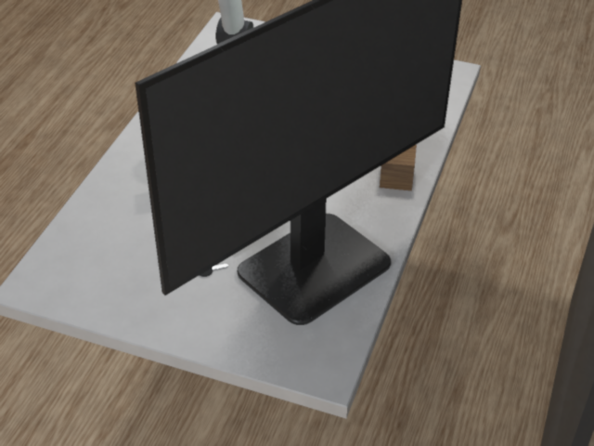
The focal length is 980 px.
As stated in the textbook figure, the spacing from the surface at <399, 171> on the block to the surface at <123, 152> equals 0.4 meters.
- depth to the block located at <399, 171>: 1.35 meters
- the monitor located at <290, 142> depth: 1.07 meters
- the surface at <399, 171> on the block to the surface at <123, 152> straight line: 0.4 meters
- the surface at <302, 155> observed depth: 1.1 meters
